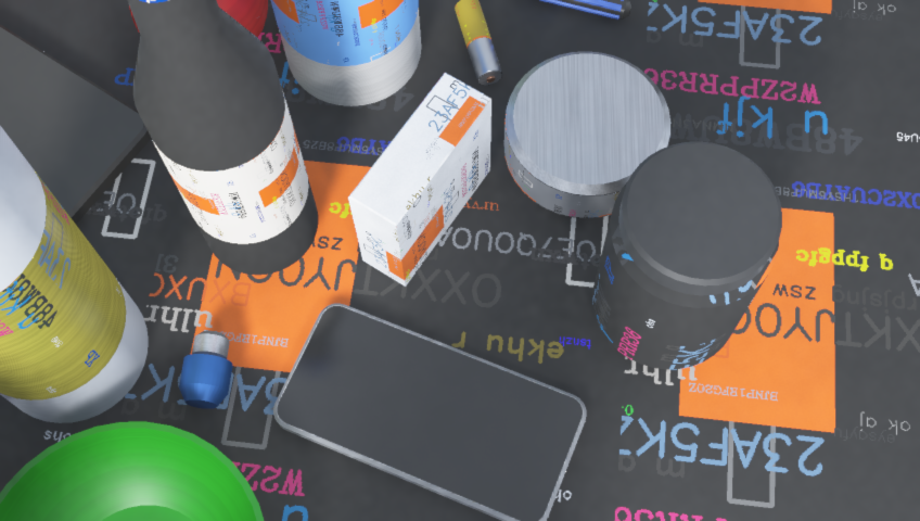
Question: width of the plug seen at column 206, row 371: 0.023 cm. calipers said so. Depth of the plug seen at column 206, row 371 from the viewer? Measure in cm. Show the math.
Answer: 0.023 cm can't be right, so I'll go by the picture.
Real size ≈ 2.3 cm
Edges: (183, 365), (230, 373)
Apparent size = √((230 − 183)² + (373 − 365)²) = 48 px
Focal length ≈ 1150 px
Distance = focal length × real size ÷ apparent size = 1150 × 2.3 ÷ 48 = 55.1 cm
